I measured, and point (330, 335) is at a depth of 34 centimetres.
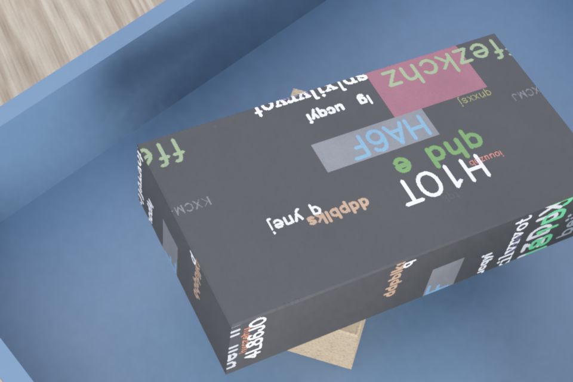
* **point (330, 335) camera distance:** 34 centimetres
